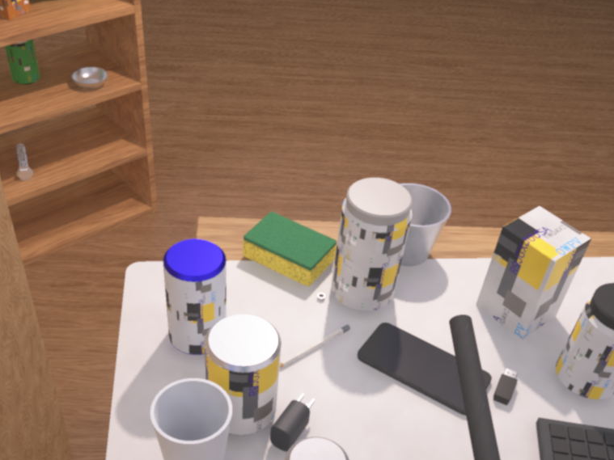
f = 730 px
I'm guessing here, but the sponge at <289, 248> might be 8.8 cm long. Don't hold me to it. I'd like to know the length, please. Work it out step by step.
Depth ≈ 92.8 cm
Opposite edges: (250, 229), (327, 266)
Span in pixels = √((327 - 250)² + (266 - 229)²) = 85 px
Real span = depth × span in pixels / focal length = 92.8 × 85 / 730 = 10.8 cm
